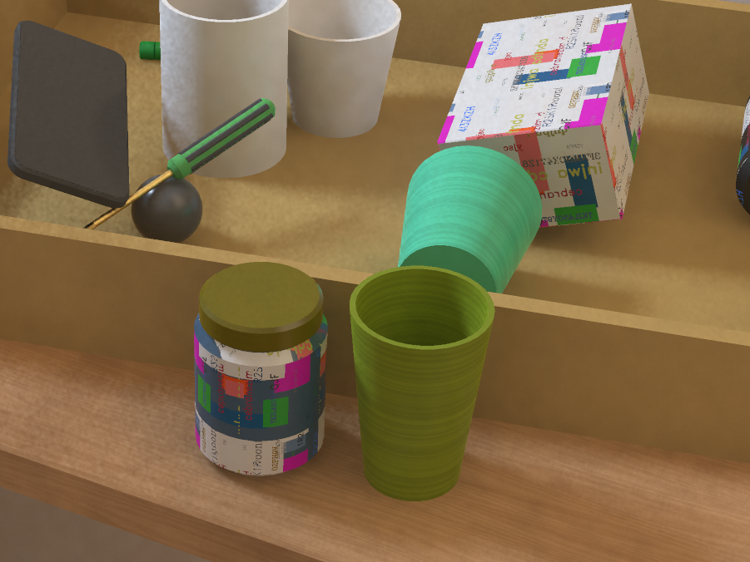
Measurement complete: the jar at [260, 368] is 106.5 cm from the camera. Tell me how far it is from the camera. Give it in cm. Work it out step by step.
Depth = 106.5 cm (as stated)
So the depth is 106.5 cm.
